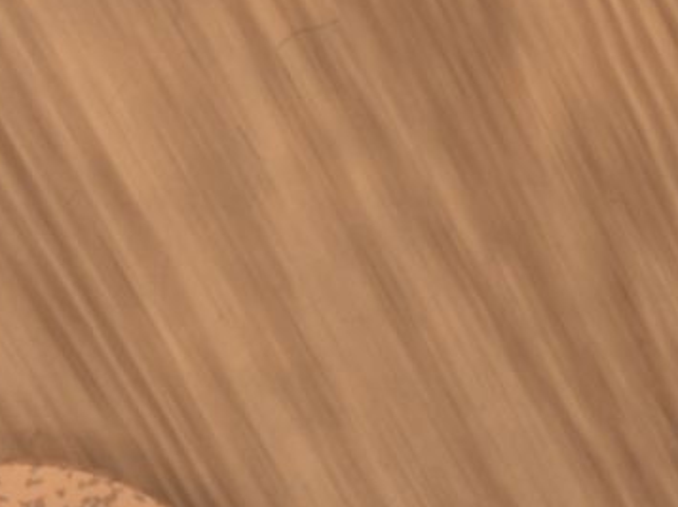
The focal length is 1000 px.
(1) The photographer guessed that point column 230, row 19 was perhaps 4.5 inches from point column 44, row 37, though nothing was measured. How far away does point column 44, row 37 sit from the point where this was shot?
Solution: 7.2 inches
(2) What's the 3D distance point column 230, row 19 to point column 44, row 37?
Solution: 1.4 inches
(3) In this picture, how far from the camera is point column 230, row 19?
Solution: 7.6 inches
